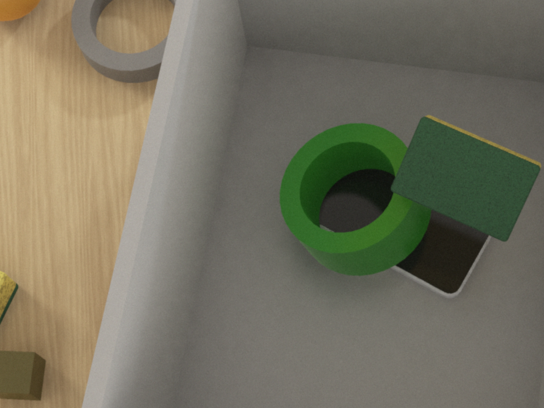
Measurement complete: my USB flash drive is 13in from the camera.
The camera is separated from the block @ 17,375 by 33in.
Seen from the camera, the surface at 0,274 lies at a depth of 34in.
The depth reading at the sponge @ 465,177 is 30in.
